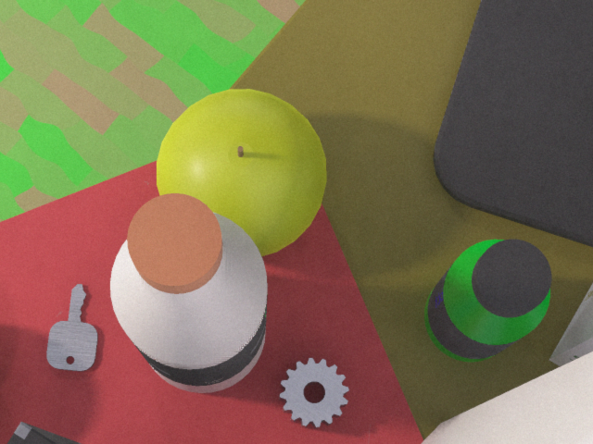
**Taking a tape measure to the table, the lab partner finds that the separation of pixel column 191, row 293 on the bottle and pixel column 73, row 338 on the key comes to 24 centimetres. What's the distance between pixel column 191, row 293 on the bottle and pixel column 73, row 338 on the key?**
24 centimetres

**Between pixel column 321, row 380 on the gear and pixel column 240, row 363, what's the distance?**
roughly 7.2 centimetres

